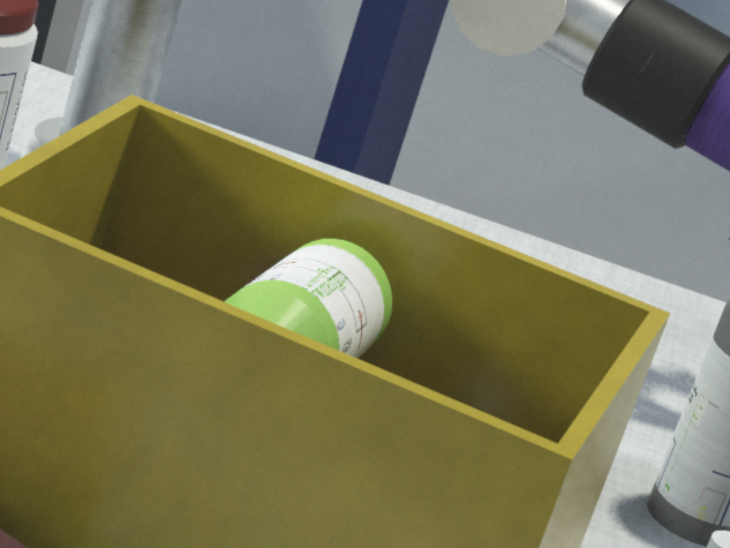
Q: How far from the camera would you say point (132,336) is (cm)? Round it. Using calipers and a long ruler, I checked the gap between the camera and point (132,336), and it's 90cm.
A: 90cm
